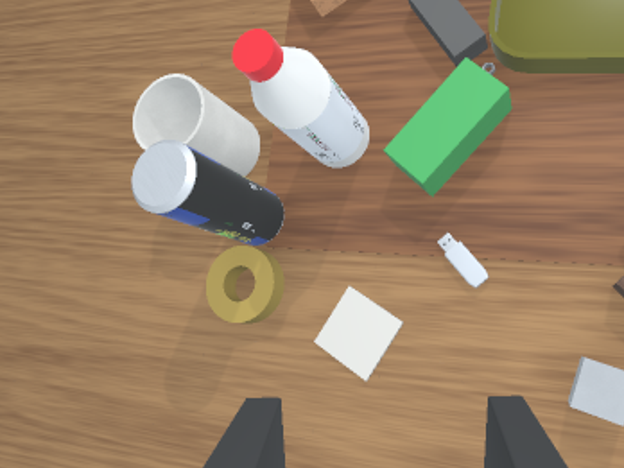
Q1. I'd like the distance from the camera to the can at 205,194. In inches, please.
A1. 15 inches

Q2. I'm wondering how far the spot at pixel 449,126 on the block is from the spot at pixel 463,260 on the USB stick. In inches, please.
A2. 4 inches

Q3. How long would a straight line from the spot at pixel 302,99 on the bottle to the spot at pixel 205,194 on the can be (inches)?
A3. 4 inches

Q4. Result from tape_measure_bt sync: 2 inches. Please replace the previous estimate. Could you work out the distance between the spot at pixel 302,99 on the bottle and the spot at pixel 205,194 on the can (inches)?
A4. 2 inches

